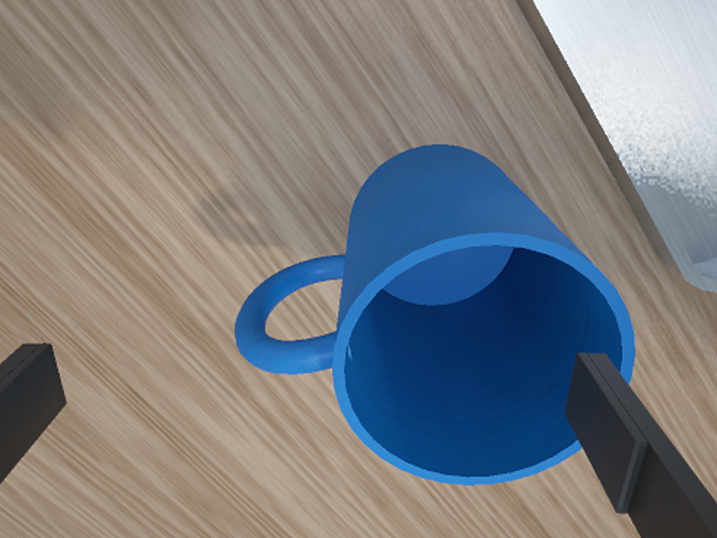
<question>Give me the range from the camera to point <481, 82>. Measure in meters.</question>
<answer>0.203 m</answer>
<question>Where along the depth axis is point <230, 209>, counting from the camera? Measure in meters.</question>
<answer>0.226 m</answer>
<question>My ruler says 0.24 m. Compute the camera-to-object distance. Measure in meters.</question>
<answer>0.24 m</answer>
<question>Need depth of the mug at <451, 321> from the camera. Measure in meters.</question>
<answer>0.237 m</answer>
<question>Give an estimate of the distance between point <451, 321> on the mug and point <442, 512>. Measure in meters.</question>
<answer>0.142 m</answer>
